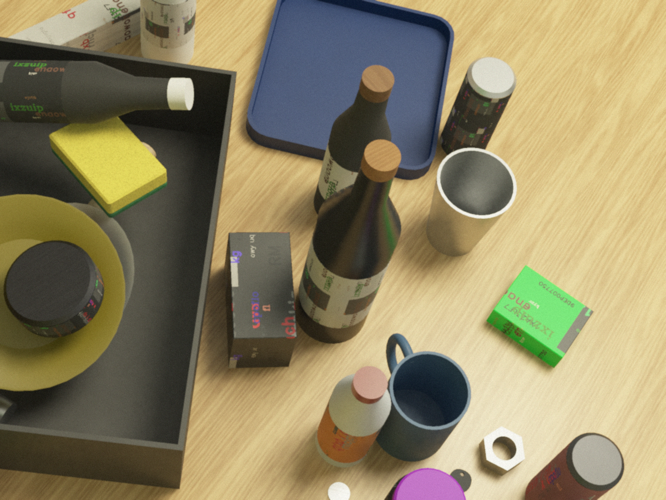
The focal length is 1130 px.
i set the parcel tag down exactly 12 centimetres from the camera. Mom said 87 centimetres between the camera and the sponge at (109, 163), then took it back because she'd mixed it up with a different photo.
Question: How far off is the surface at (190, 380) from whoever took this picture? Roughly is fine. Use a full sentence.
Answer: The range from the camera to the surface at (190, 380) is 99 centimetres.

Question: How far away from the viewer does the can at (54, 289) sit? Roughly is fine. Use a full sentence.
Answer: The camera depth at the can at (54, 289) is 101 centimetres.

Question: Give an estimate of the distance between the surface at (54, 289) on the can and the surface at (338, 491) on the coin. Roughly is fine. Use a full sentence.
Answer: Taking depth into account, the surface at (54, 289) on the can and the surface at (338, 491) on the coin are 33 centimetres apart.

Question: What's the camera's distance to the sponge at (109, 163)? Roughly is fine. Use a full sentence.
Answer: Seen from the camera, the sponge at (109, 163) lies at a depth of 108 centimetres.

